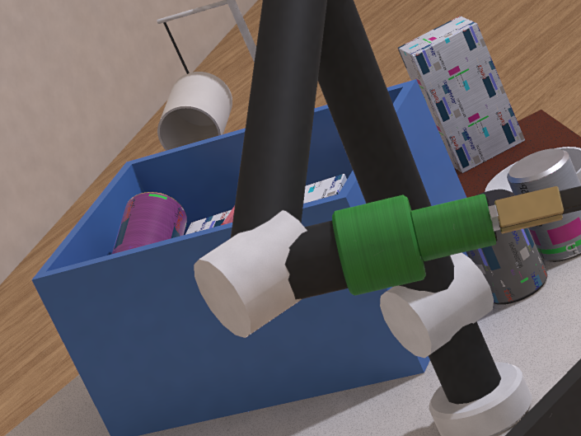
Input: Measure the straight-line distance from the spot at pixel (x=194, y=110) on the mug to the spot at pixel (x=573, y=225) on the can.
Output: 64cm
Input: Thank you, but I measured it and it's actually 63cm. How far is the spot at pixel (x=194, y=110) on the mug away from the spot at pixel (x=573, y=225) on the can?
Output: 63cm
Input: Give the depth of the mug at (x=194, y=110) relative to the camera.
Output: 287cm
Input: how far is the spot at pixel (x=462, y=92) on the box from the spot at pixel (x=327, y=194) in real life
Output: 37cm
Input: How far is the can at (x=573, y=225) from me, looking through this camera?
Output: 244cm
